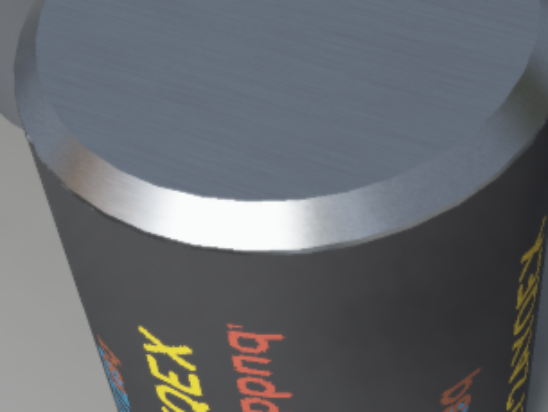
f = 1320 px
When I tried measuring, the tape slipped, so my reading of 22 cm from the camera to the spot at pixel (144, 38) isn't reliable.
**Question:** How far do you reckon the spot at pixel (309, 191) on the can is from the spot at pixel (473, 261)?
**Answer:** Approximately 2.7 cm.

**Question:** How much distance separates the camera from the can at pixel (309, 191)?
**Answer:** Approximately 15.6 cm.

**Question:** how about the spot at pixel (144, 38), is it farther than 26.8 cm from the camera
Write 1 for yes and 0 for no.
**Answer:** 0

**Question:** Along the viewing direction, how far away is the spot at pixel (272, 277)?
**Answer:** Approximately 16.1 cm.

